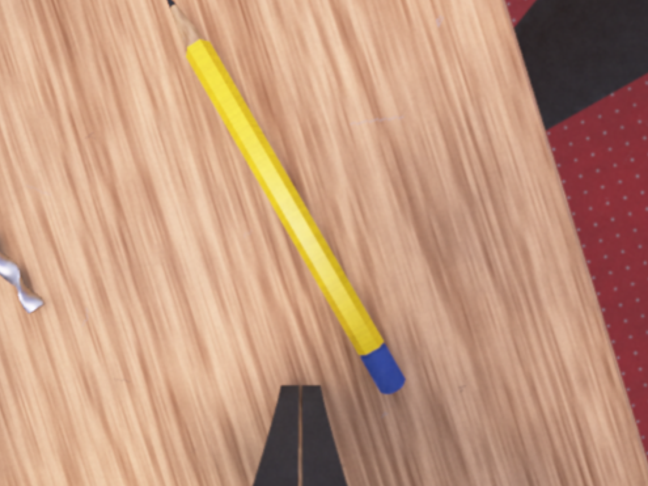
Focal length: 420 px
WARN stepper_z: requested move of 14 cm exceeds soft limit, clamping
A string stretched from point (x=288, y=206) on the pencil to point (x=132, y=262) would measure 6 cm.
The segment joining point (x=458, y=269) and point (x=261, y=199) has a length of 7 cm.
